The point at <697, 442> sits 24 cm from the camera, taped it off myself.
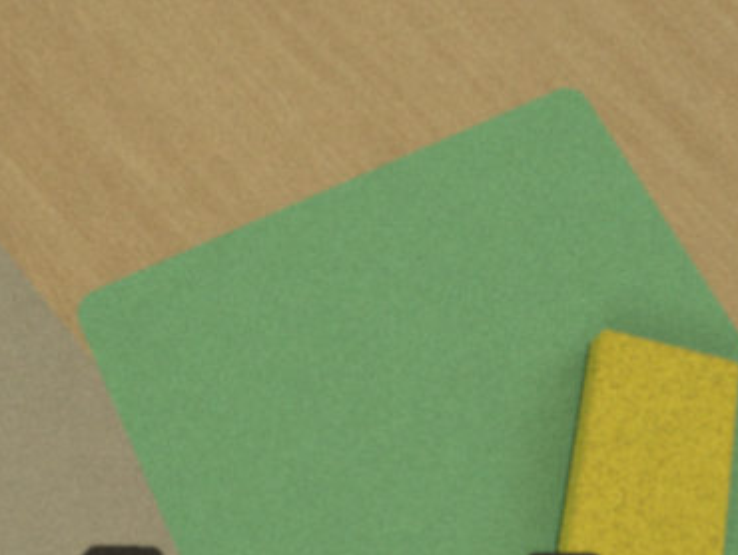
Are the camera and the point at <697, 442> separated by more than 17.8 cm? yes
